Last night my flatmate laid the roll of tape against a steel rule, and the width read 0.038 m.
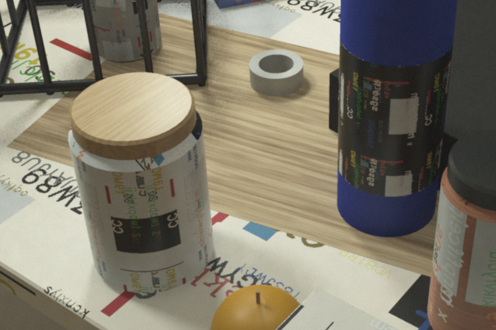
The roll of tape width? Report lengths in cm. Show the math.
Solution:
Actual size = 3.8 cm (your figure)
So the width is 3.8 cm.
